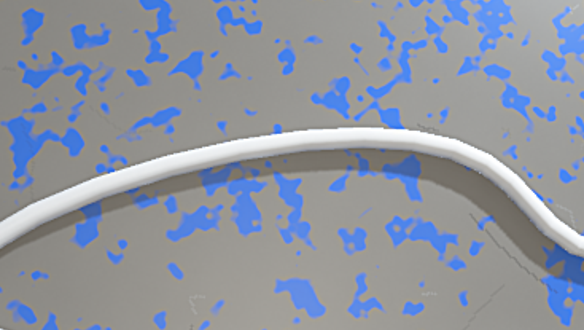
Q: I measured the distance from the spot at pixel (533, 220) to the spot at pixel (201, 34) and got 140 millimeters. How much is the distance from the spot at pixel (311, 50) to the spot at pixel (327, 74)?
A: 11 millimeters
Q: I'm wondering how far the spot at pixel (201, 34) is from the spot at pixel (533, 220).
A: 140 millimeters
